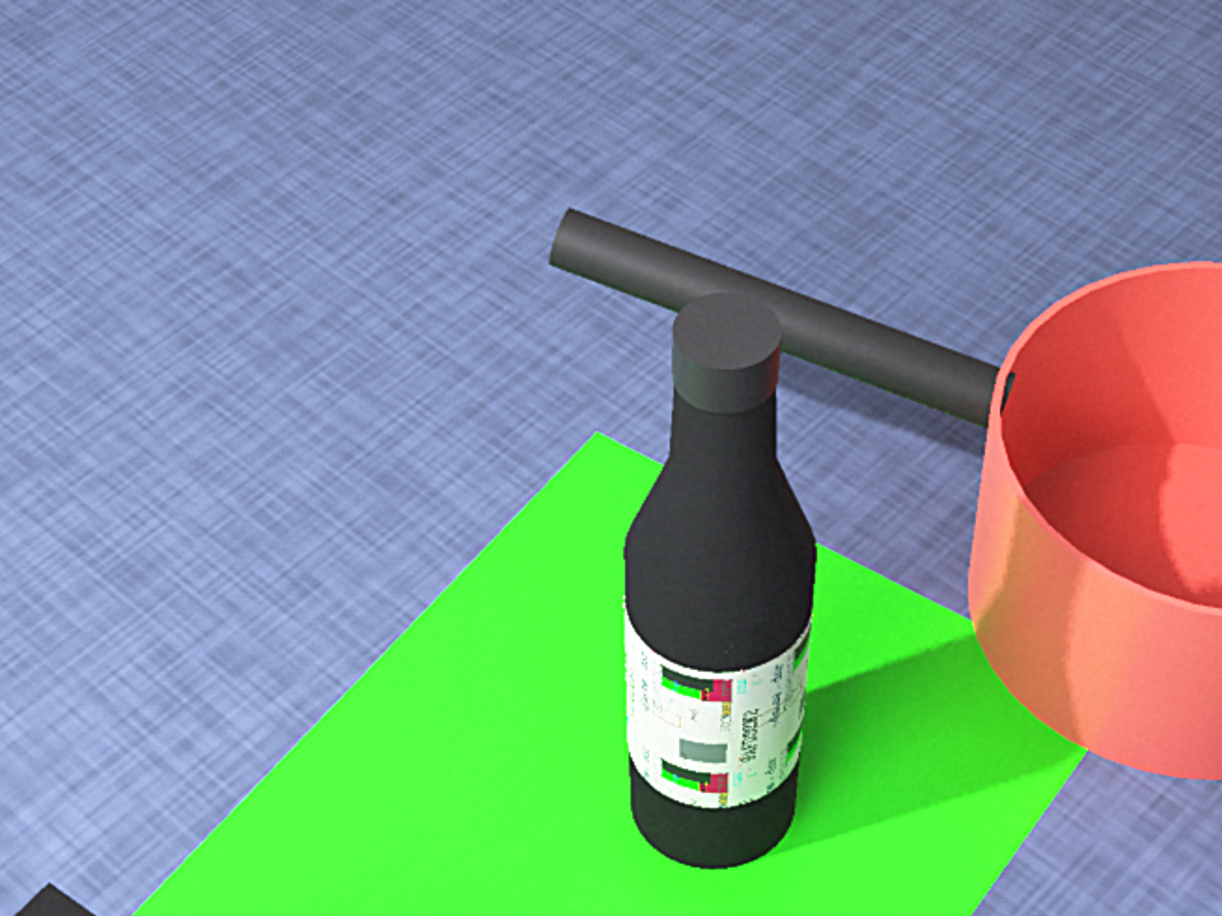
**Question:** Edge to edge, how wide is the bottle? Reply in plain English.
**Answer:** About 5.7cm across.

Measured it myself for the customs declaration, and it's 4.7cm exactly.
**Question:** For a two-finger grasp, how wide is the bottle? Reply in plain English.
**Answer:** 4.7cm

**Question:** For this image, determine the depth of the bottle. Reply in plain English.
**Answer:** It's 53cm away.

